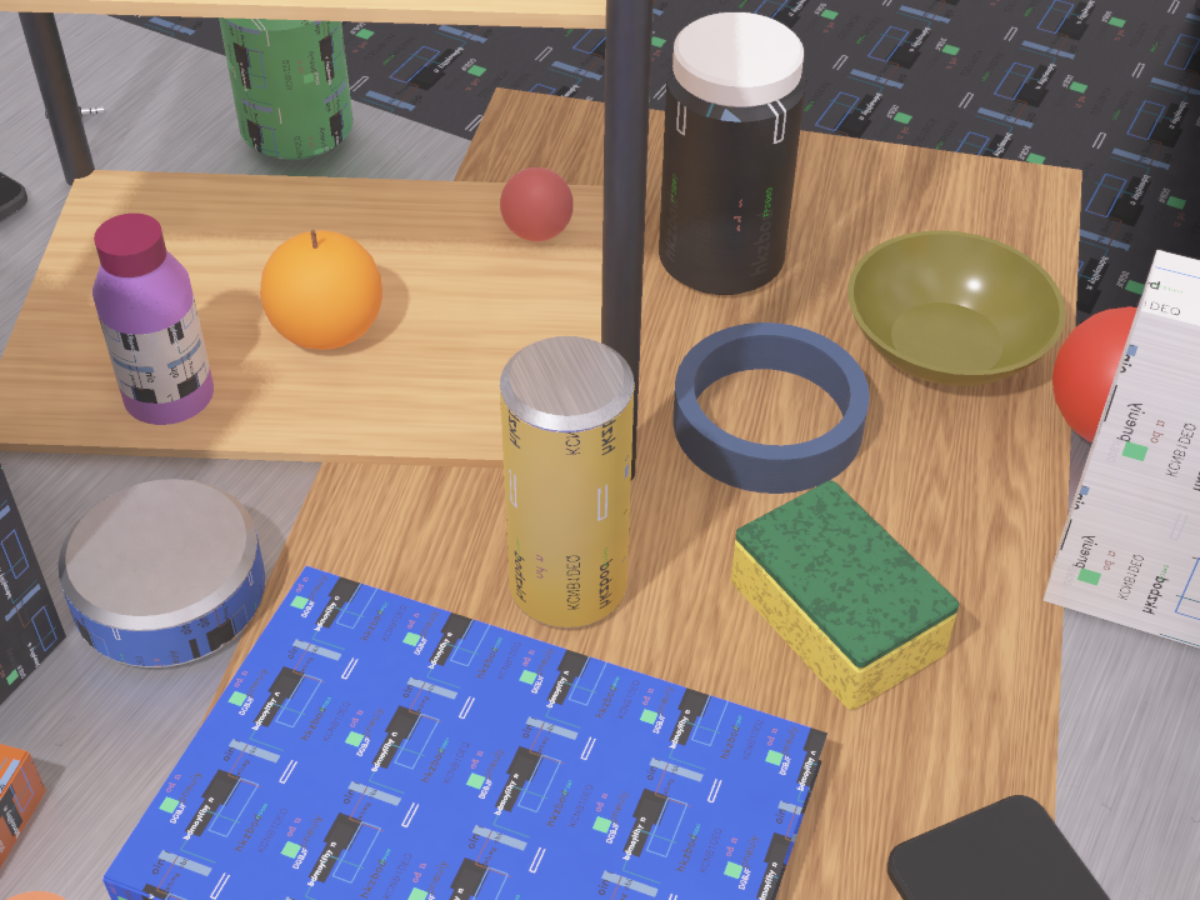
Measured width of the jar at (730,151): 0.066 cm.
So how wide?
Roughly 0.066 metres. The 0.066 cm figure must have the wrong number or unit.
